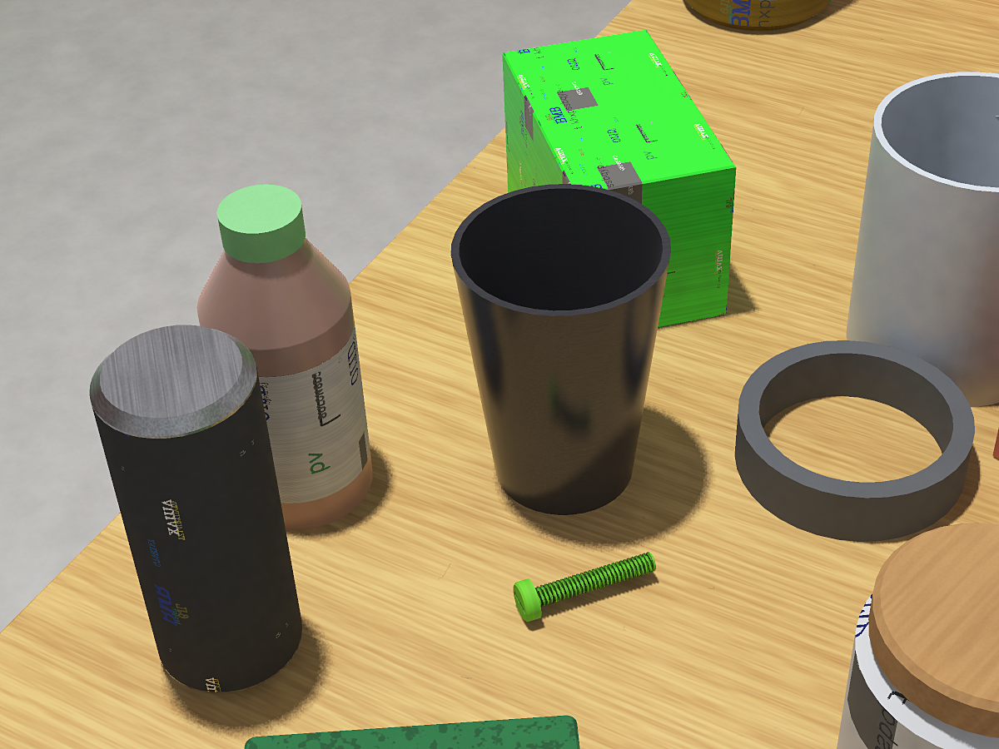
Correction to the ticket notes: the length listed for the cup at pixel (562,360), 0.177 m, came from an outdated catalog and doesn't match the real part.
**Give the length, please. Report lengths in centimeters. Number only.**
12.8

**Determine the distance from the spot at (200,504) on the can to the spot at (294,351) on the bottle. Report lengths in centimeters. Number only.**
8.7

